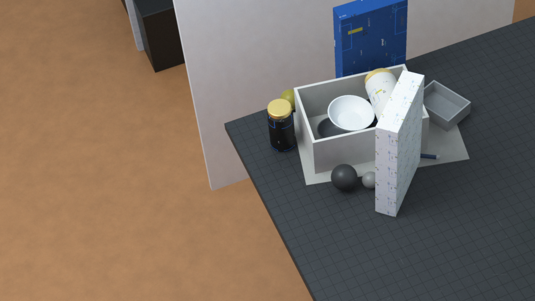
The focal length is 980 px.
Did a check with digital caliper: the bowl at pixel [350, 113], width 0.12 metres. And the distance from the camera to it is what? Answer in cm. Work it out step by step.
Physical size = 12.0 cm (your figure)
Opposite edges: (328, 113), (374, 113)
Size in the image = 374 − 328 = 46 px
Distance from the camera = focal length × physical size / size in the image = 980 × 12.0 / 46 = 255.7 cm
